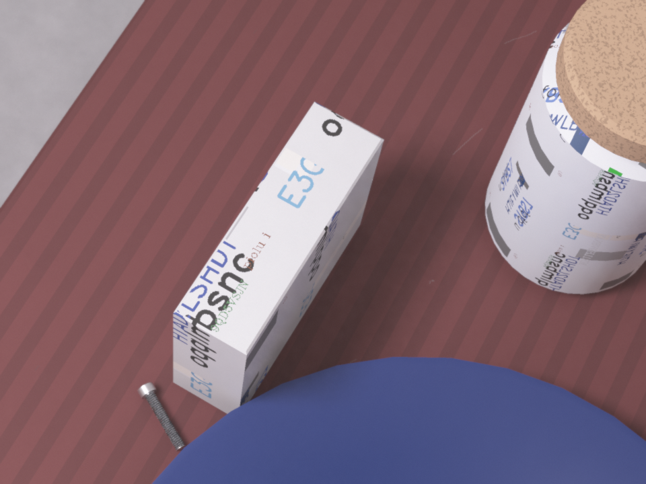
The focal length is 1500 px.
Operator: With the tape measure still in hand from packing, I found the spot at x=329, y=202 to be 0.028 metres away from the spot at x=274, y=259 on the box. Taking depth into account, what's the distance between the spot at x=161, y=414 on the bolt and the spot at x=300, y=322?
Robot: approx. 0.063 metres
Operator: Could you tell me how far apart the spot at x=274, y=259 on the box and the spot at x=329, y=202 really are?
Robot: 0.028 metres
